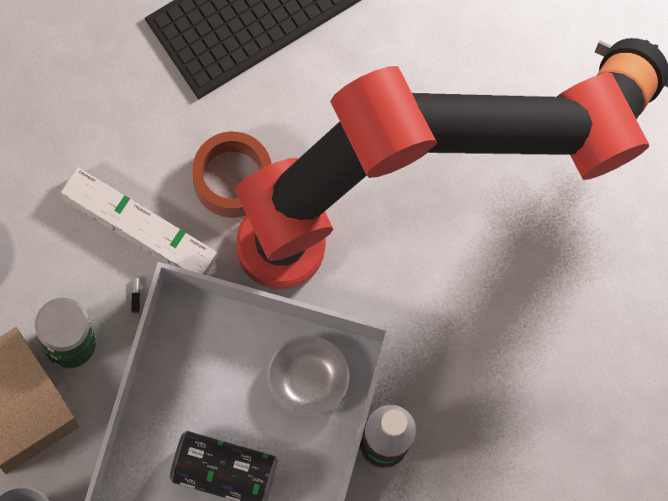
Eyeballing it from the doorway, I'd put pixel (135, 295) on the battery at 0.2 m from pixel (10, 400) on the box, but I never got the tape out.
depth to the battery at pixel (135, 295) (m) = 2.6
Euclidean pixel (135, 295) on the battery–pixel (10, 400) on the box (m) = 0.22
